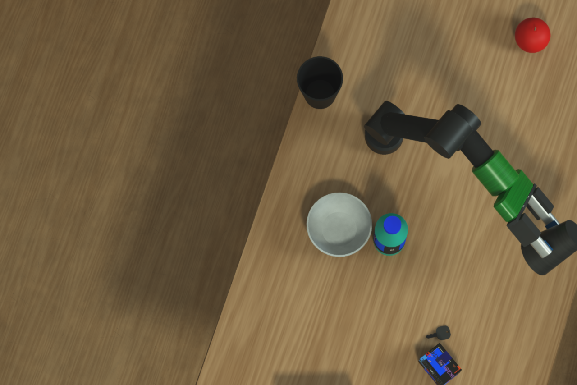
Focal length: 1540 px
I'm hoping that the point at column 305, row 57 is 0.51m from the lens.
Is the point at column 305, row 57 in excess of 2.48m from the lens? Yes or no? Yes
